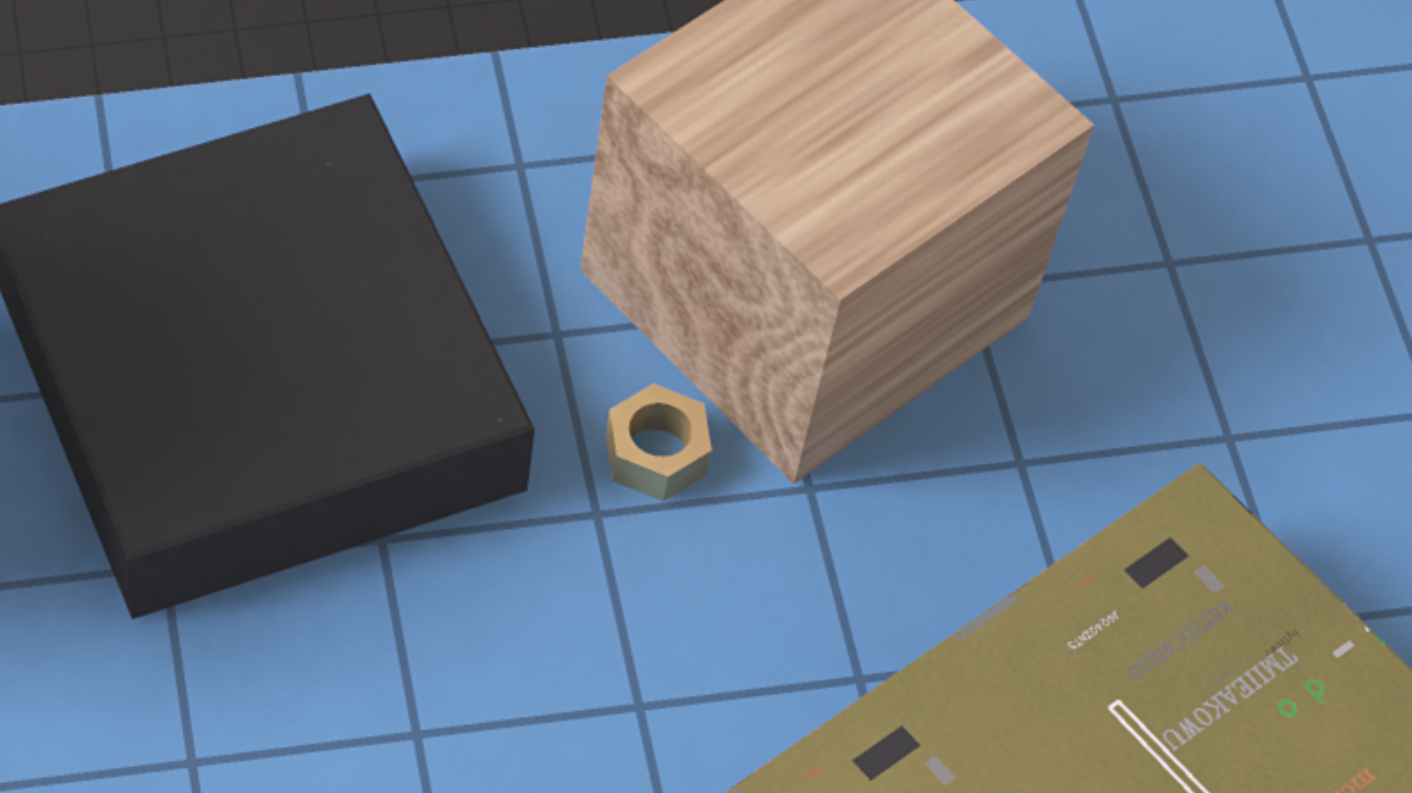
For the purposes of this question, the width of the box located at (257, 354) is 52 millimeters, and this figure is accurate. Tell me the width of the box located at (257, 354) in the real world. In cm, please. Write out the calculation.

Physical span ≈ 5.2 cm, as given
No estimate is needed, so the answer is 5.2 cm.
